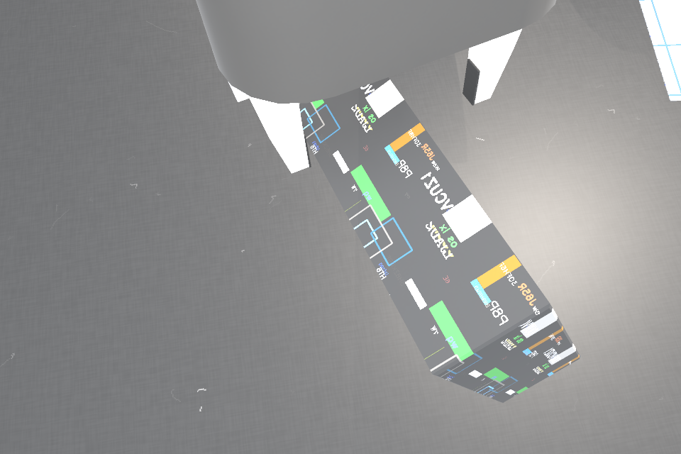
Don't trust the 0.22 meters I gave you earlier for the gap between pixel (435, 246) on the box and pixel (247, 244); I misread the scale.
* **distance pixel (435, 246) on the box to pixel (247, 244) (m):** 0.26
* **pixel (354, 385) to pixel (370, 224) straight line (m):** 0.22
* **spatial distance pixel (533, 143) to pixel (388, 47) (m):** 0.32
